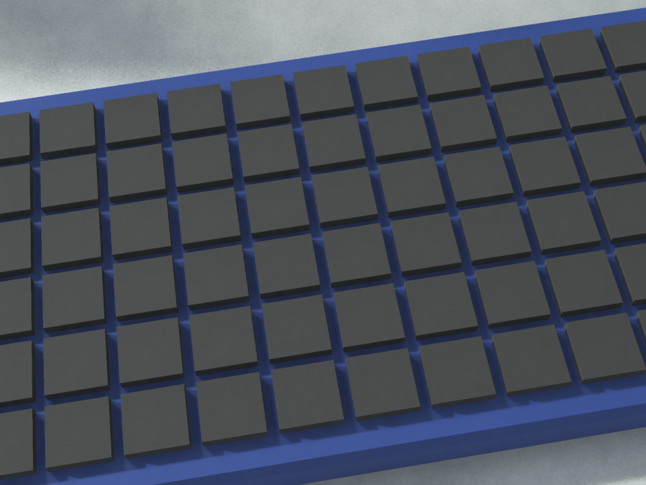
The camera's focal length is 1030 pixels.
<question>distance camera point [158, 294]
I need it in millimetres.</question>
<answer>272</answer>
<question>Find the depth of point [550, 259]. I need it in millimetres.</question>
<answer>273</answer>
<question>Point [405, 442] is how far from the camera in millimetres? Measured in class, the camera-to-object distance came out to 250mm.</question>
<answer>250</answer>
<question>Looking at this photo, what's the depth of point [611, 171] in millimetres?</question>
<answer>285</answer>
